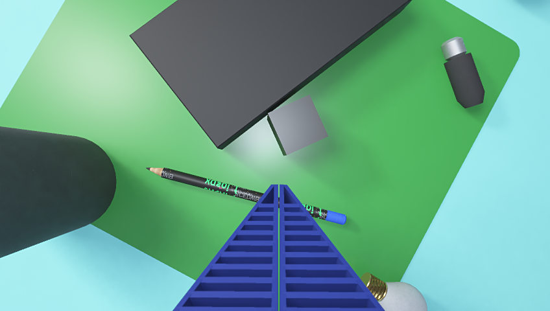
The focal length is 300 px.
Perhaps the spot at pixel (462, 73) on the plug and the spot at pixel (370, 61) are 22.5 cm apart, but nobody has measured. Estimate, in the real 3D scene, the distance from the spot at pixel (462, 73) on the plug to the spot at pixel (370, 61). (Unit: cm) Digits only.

6.2

